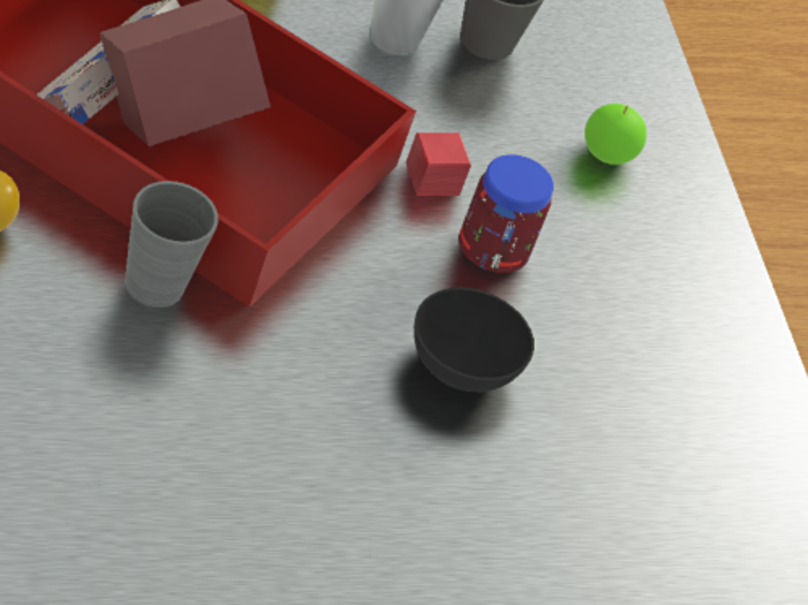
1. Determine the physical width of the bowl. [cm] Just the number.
11
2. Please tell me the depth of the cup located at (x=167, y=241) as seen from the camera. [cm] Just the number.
309
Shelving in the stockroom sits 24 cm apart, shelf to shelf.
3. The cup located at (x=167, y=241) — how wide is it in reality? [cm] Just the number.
7
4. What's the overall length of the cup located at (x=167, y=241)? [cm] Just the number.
11
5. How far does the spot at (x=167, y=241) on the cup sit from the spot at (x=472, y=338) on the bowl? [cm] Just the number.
32
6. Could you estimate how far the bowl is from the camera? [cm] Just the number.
321
